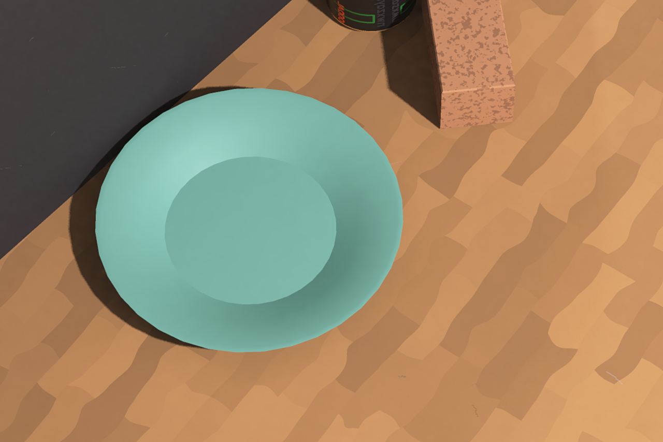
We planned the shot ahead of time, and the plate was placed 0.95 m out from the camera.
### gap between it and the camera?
0.95 m.

